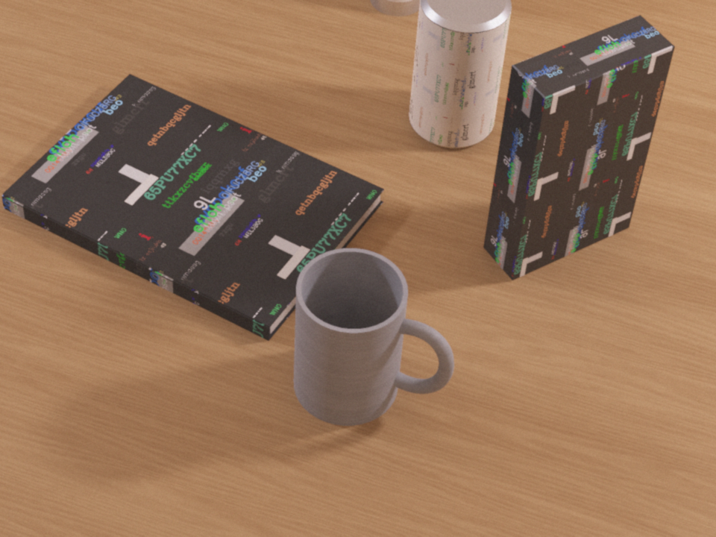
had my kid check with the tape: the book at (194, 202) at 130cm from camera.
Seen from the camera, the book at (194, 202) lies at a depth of 130cm.
